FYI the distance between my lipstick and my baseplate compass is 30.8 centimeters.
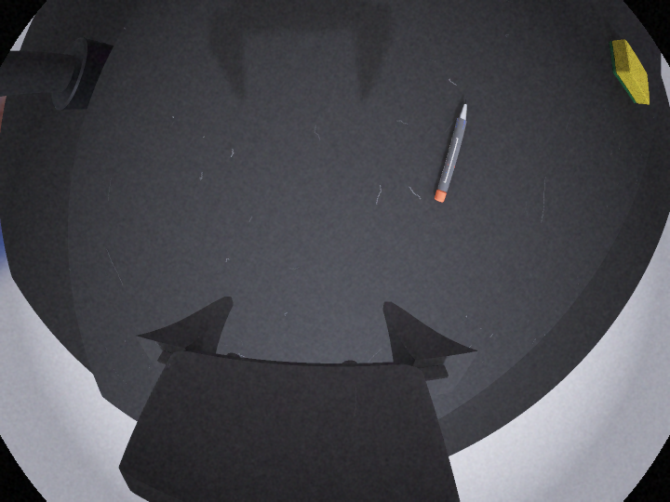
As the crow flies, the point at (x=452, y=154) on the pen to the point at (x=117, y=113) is 30.6 centimeters.
